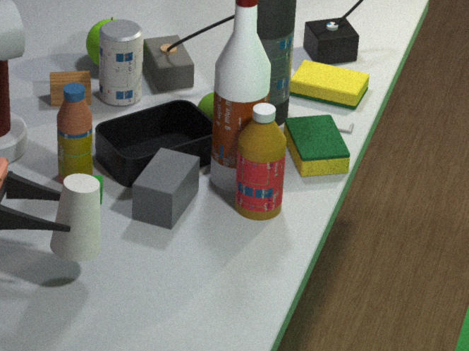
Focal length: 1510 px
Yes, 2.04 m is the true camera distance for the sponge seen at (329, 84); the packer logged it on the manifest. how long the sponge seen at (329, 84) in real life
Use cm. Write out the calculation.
Depth = 204.0 cm (from the question)
Edges: (292, 76), (365, 92)
Span in pixels = √((365 − 292)² + (92 − 76)²) = 75 px
Physical span = depth × span in pixels / focal length = 204.0 × 75 / 1510 = 10.1 cm
